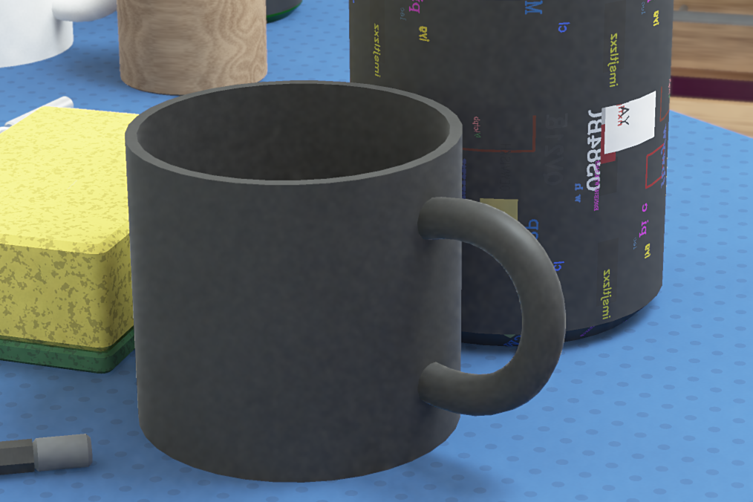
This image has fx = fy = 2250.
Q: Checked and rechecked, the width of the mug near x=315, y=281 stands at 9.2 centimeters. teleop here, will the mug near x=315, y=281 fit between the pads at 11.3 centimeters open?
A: Yes
